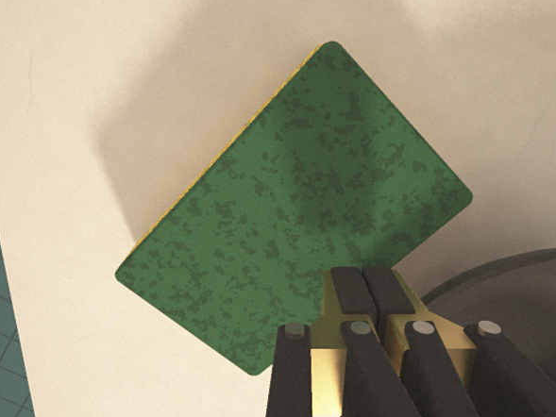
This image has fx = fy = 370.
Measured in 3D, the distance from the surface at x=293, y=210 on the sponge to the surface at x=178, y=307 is 6 cm.
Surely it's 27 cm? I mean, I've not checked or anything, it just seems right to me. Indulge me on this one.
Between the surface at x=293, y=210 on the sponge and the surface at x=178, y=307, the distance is 6 cm.
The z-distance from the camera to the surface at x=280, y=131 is 11 cm.
